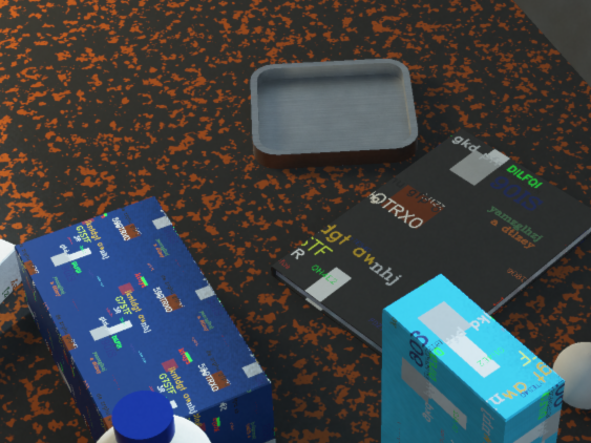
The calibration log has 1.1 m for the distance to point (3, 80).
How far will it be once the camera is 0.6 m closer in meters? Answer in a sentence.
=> Going by the figure you gave, it's 0.5 m.
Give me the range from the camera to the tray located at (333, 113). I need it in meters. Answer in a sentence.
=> It's 1.057 m away.
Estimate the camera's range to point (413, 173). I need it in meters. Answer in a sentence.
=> That's 1.002 m.
